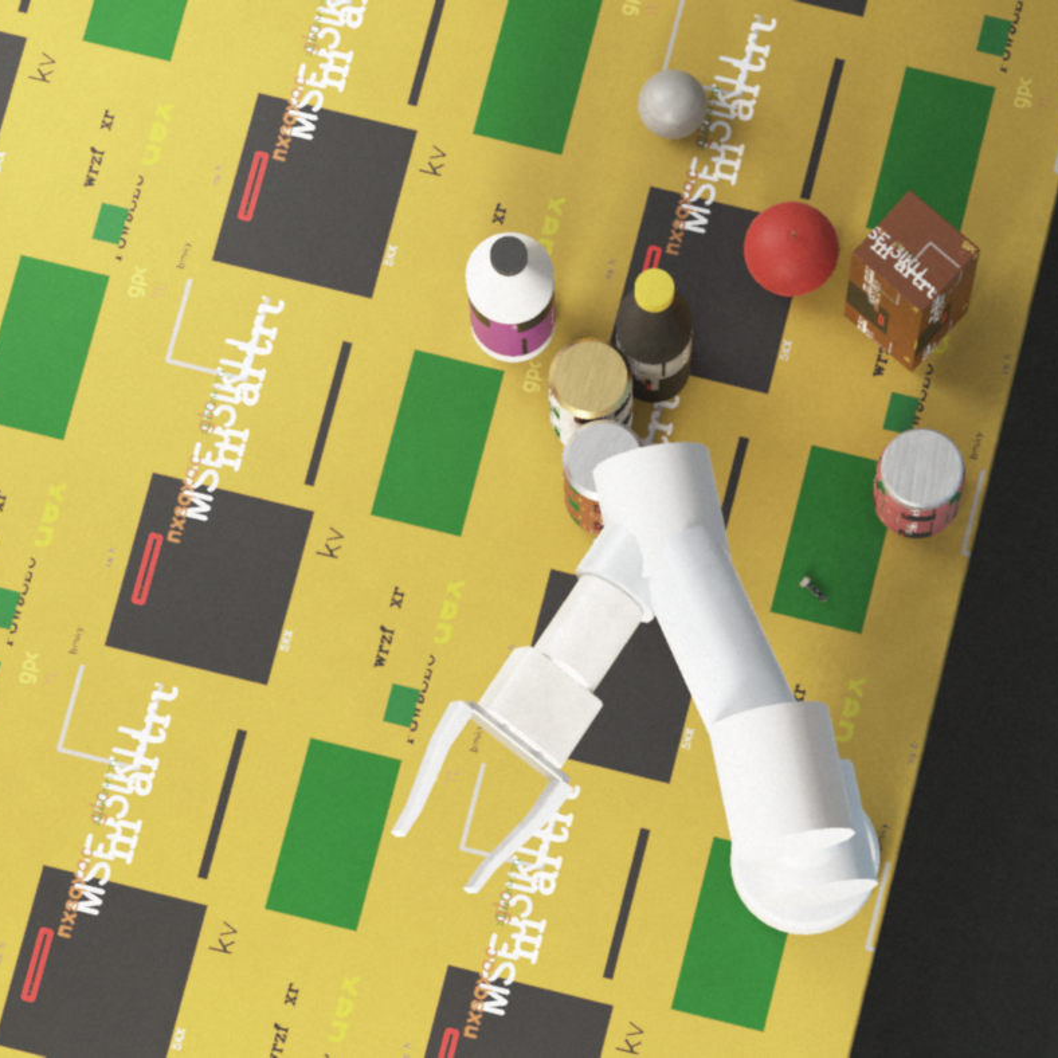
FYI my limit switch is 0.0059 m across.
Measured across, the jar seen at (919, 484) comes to 0.07 m.
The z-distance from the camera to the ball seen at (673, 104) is 4.61 m.
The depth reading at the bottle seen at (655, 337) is 4.45 m.
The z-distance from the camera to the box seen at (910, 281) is 4.45 m.
